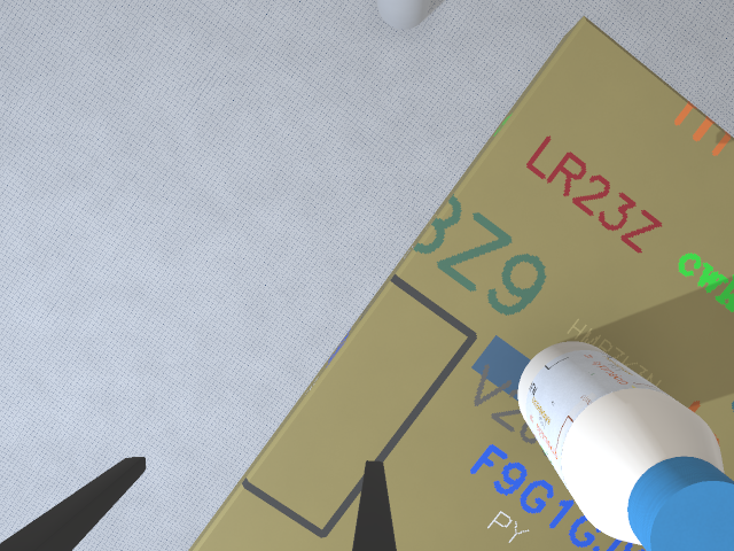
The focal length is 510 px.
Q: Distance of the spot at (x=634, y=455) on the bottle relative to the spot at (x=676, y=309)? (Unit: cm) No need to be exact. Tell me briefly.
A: ~11 cm
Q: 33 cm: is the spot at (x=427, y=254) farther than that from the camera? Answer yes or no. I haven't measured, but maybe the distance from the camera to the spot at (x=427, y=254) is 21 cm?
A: no
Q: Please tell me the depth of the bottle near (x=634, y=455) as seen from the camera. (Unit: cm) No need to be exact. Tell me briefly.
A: About 14 cm from the camera.
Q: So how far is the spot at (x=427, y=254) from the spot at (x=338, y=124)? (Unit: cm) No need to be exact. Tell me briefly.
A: Roughly 73 cm.
